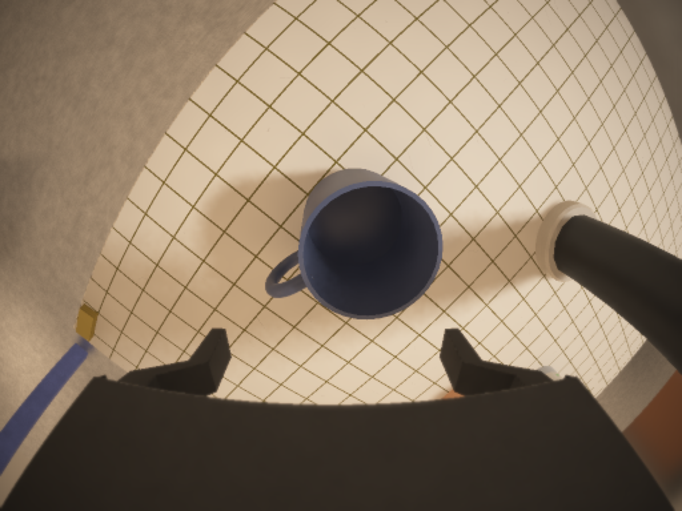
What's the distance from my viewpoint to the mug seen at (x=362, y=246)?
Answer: about 275 millimetres
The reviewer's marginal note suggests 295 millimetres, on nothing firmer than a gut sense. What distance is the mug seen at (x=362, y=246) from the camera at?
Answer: about 275 millimetres
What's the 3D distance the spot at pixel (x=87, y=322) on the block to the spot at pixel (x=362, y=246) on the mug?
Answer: about 317 millimetres
